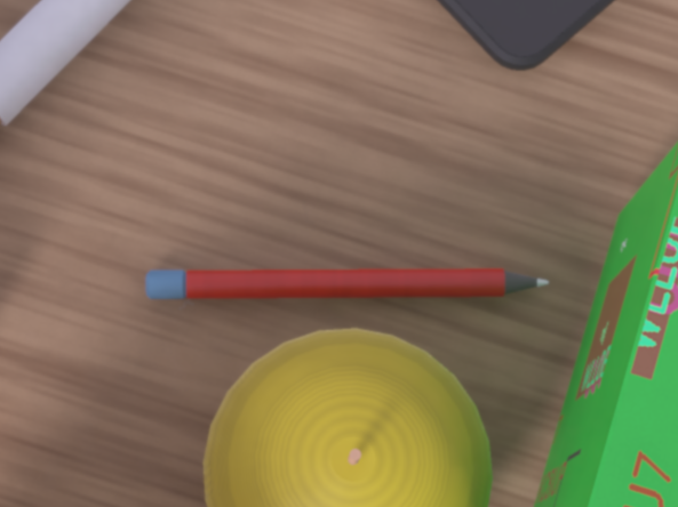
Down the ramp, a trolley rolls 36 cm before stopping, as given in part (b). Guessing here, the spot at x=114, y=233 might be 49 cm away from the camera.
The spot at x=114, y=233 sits 47.4 cm from the camera.
